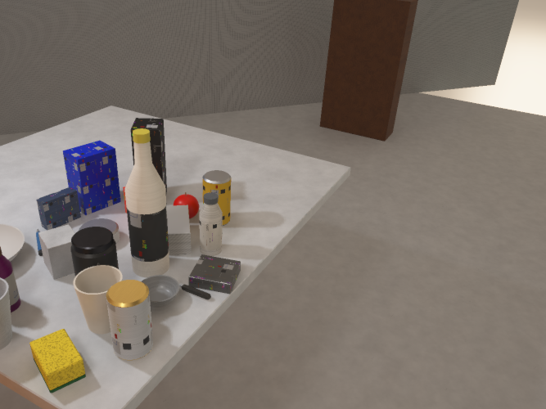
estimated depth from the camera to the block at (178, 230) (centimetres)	106.1
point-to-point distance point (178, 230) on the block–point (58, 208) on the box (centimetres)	29.9
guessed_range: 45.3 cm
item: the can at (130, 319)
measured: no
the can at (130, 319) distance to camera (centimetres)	76.7
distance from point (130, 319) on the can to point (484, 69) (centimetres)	538.4
